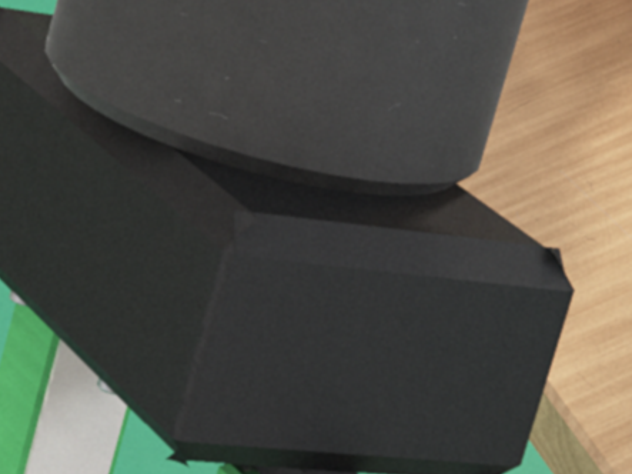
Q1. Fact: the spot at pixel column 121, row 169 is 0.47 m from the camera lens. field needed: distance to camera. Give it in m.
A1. The answer is 0.47 m.

